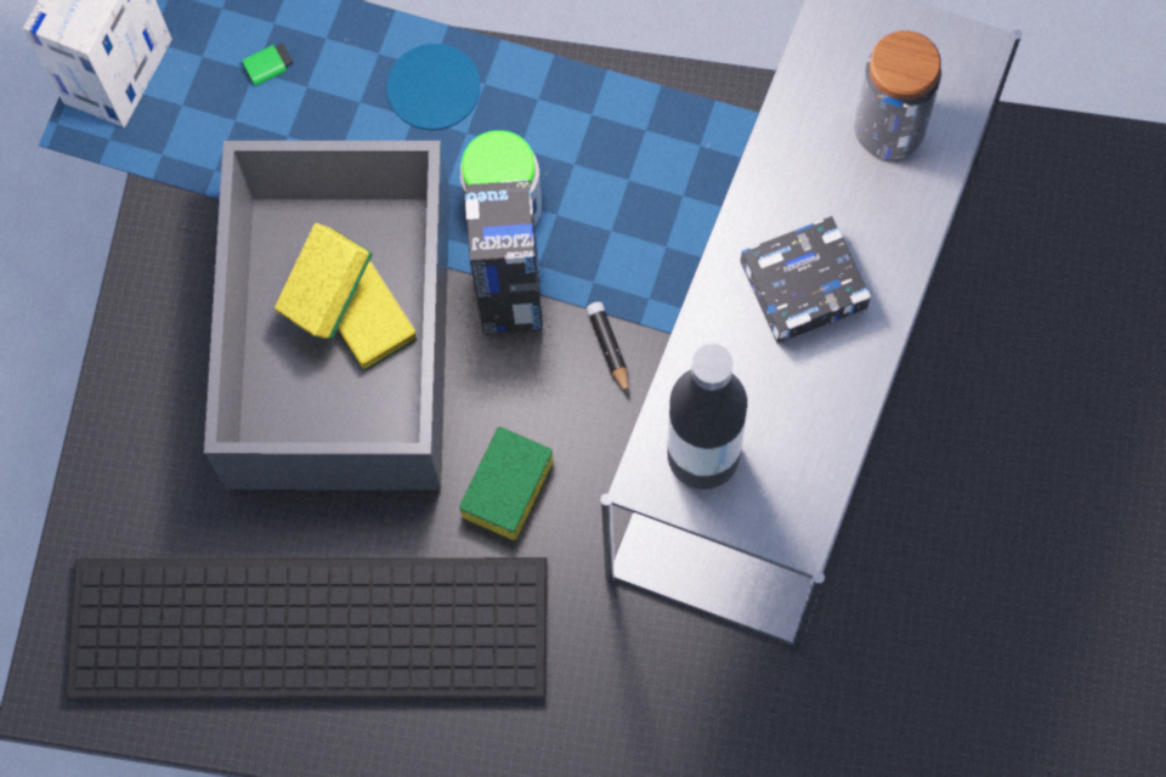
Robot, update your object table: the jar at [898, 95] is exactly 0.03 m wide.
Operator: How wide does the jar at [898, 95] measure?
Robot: From what you told me, 0.03 m.
